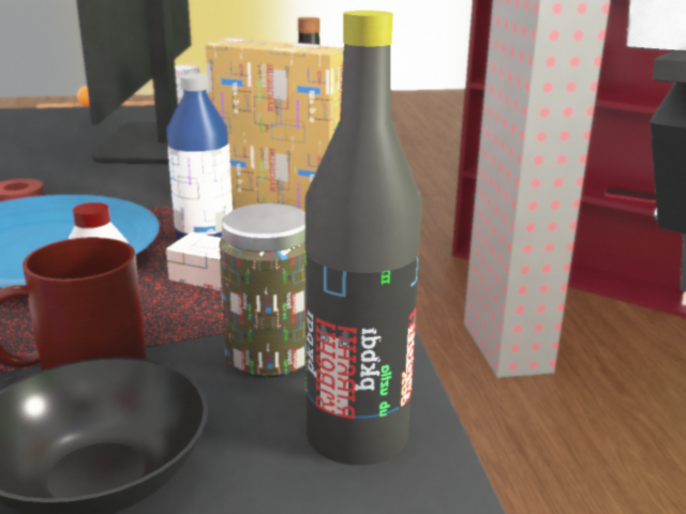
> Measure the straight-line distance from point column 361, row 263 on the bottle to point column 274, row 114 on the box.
18.6 in
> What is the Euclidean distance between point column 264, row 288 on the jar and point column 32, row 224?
18.1 in
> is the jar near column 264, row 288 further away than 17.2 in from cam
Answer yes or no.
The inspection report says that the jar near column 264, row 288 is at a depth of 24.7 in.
yes
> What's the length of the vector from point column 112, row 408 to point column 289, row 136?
18.3 in
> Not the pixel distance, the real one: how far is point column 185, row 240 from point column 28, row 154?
22.4 in
